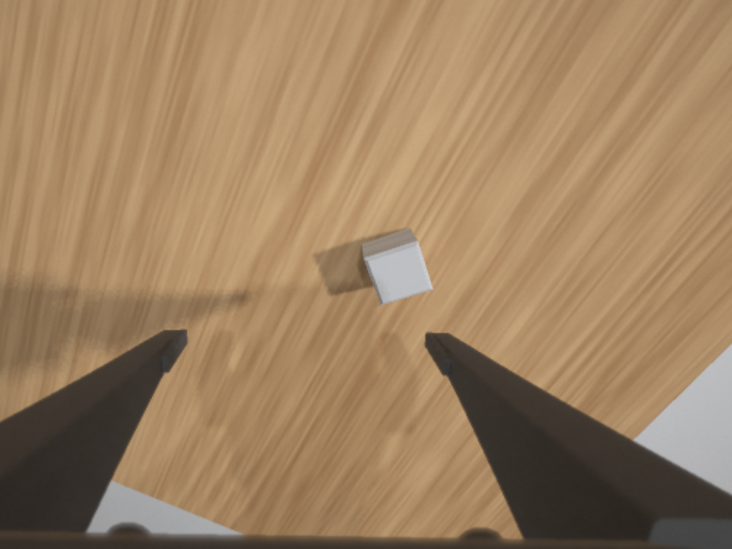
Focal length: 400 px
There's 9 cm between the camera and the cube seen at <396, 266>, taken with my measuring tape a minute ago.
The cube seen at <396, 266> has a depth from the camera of 9 cm.
